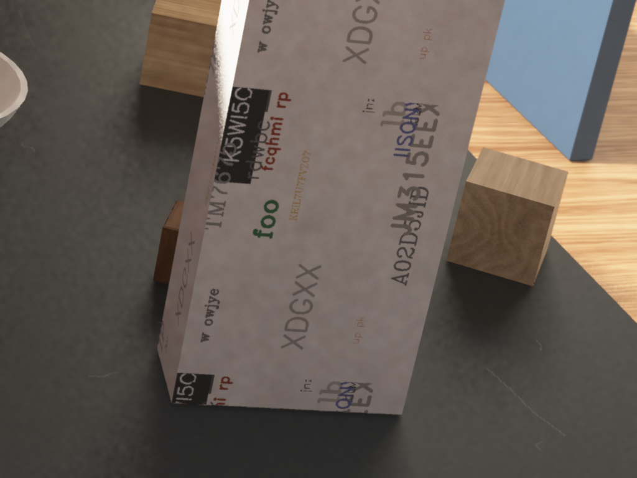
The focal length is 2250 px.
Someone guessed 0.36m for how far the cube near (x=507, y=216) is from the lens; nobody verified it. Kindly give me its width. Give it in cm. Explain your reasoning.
Depth ≈ 93.8 cm
Edges: (460, 203), (552, 229)
Apparent size = √((552 - 460)² + (229 - 203)²) = 96 px
True size = depth · apparent size / focal length = 93.8 · 96 / 2250 = 4.0 cm
